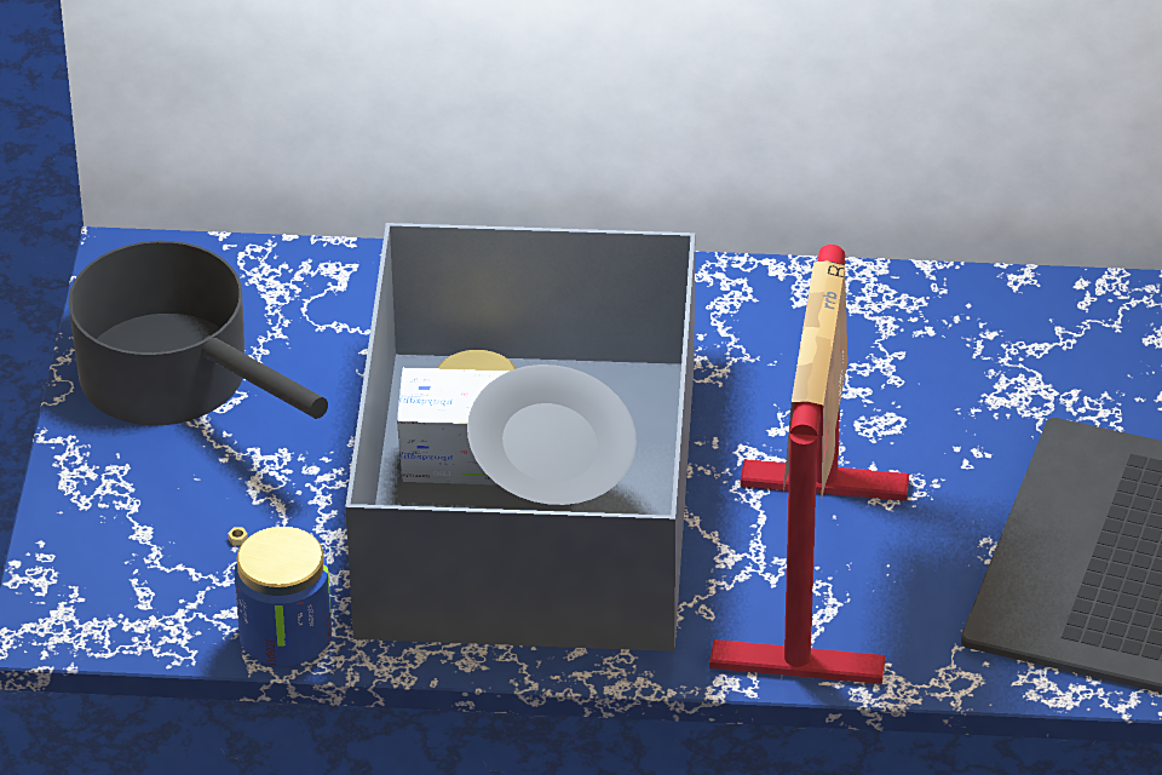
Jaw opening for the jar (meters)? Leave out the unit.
0.09
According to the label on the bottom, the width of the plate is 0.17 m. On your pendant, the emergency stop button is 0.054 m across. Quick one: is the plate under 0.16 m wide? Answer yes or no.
no
